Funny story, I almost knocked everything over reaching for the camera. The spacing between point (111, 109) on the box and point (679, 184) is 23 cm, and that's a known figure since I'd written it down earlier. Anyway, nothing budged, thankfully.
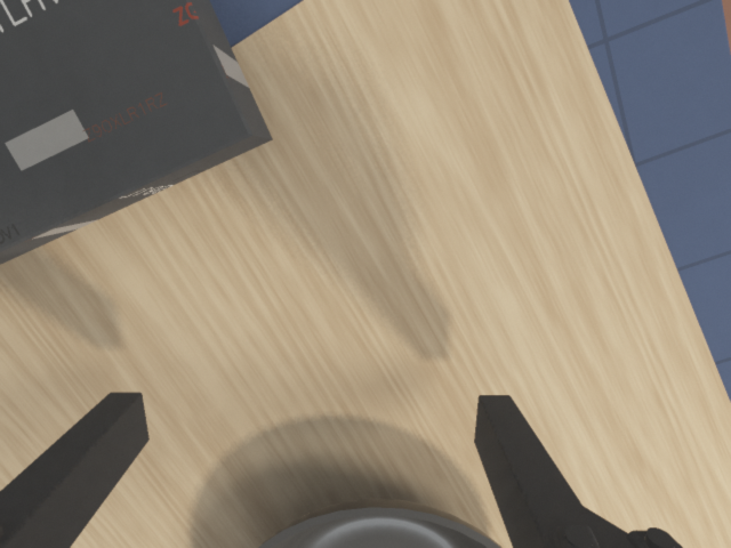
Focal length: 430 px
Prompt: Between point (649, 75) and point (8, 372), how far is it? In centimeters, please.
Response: 32.7

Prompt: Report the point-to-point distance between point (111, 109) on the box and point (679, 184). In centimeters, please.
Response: 23

